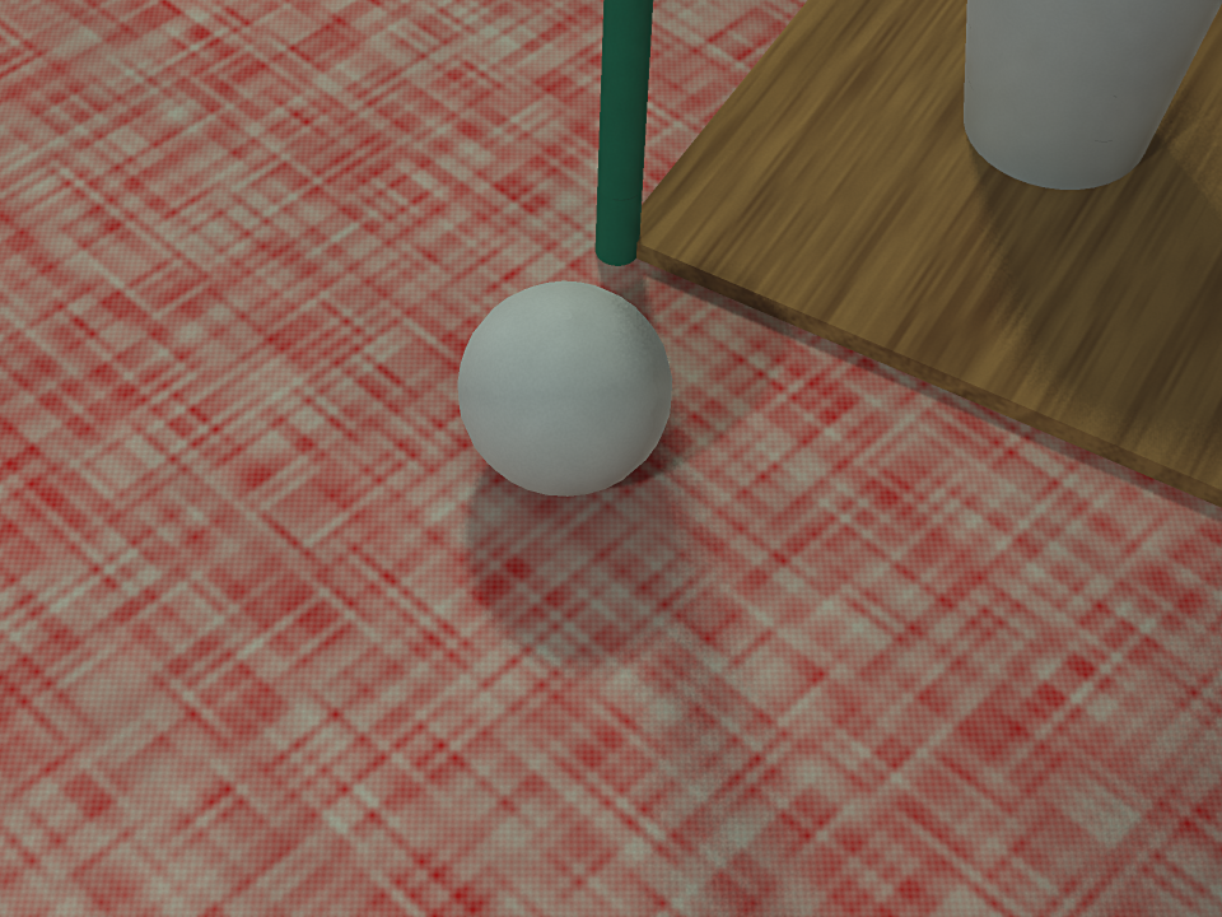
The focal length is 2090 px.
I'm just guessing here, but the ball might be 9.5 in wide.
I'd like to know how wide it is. Approximately 2.2 in
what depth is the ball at Approximately 20.6 in
